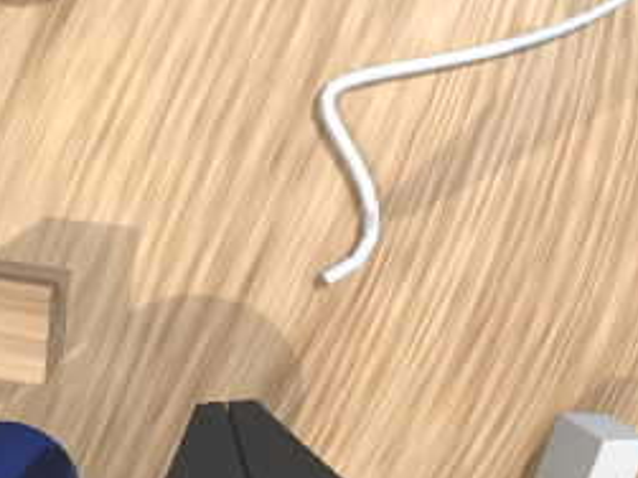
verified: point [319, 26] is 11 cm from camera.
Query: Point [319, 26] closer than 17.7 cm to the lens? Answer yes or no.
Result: yes
